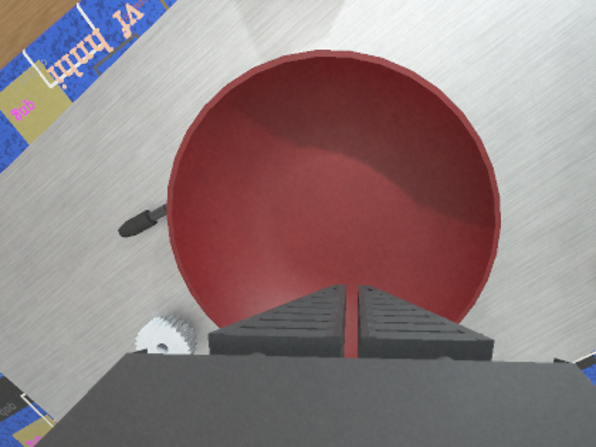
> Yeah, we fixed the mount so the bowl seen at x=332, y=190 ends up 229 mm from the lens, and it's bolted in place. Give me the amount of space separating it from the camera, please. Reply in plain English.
229 mm from the camera.
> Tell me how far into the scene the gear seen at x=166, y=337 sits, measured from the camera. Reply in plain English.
The camera is 259 mm from the gear seen at x=166, y=337.
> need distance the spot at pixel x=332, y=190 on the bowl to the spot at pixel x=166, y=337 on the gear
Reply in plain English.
It comes to 131 mm.
